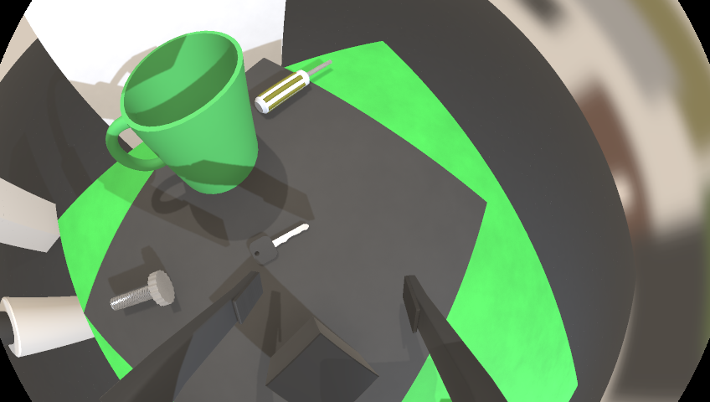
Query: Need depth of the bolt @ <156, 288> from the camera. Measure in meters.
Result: approximately 0.127 m
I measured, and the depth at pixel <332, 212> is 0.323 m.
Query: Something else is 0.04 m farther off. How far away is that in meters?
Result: 0.363 m
